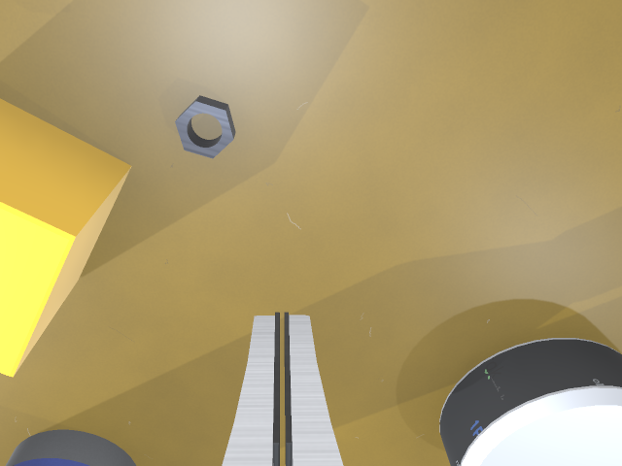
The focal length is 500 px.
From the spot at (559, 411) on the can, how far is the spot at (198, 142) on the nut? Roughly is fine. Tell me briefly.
About 6in, straight-line.
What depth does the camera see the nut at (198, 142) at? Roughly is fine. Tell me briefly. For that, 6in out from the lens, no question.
That's 6in.
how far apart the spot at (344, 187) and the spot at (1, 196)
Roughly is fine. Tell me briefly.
Straight line: 4in.
